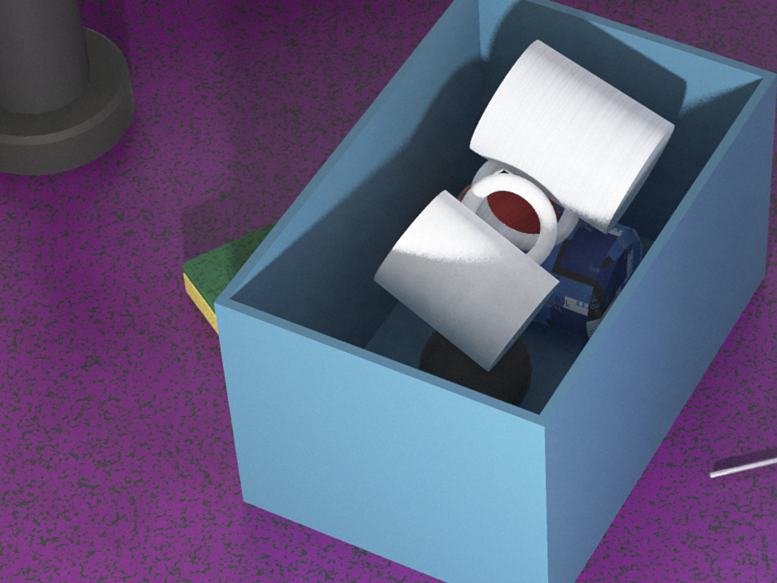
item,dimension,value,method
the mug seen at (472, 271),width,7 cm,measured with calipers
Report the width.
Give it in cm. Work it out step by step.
True span ≈ 7.0 cm (as stated)
There's nothing to calculate: the width is 7.0 cm.
